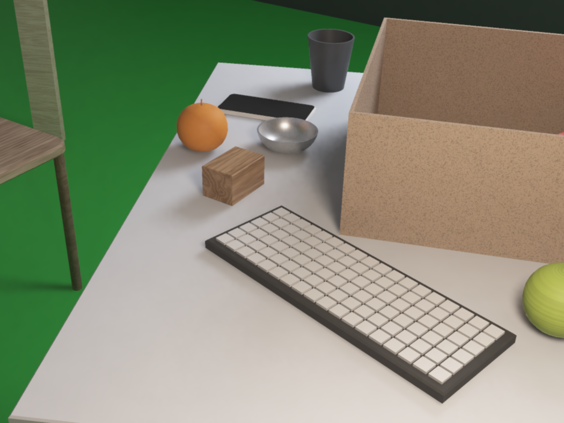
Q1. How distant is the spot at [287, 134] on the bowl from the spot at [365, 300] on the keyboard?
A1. 17.7 inches.

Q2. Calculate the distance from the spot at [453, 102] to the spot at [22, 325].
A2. 52.6 inches.

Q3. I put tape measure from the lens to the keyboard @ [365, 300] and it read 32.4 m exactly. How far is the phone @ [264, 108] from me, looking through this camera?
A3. 51 inches.

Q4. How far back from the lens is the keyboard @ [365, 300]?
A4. About 32.4 inches, going by the photo. Is 32.4 m a typo?

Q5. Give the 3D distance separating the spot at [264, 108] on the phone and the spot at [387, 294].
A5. 21.8 inches.

